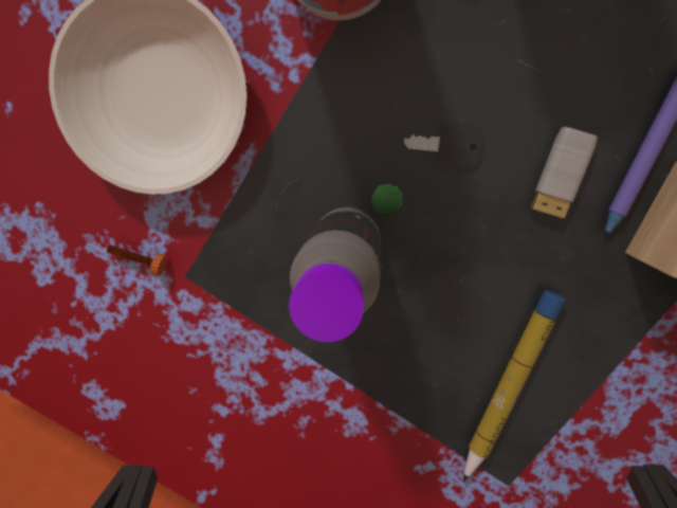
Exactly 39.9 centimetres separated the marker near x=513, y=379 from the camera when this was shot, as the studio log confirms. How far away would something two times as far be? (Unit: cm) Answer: 79.8 centimetres
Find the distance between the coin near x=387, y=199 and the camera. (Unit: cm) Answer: roughly 38.8 centimetres
